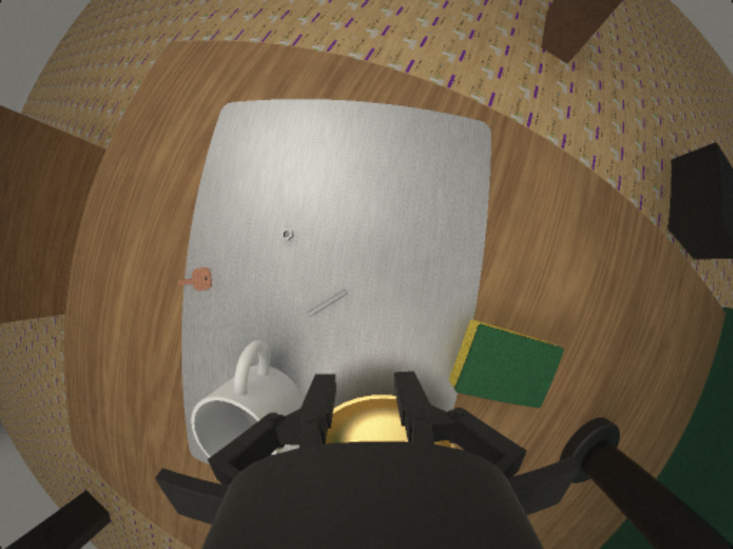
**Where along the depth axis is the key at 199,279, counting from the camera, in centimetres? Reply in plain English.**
The camera sees the key at 199,279 at a depth of 25 cm.

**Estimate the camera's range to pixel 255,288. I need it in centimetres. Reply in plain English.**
The camera sees pixel 255,288 at a depth of 25 cm.

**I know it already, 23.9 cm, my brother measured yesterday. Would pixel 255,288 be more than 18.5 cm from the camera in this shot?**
yes

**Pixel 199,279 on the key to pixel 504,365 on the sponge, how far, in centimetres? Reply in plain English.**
The segment joining pixel 199,279 on the key and pixel 504,365 on the sponge has a length of 28.1 cm.

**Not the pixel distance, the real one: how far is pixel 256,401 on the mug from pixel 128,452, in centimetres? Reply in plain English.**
The distance from pixel 256,401 on the mug to pixel 128,452 is 34 cm.

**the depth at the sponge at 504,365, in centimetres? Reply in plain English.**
The camera is separated from the sponge at 504,365 by 20.2 cm.

